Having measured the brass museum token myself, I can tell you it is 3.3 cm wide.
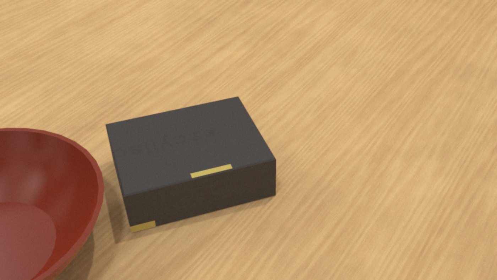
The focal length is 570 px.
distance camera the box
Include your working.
Real size ~ 8.9 cm
Endpoints: (118, 178), (265, 141)
Apparent size = sqrt((265 - 118)**2 + (178 - 141)**2) = 152 px
Distance = focal length * real size / apparent size = 570 * 8.9 / 152 = 33.4 cm
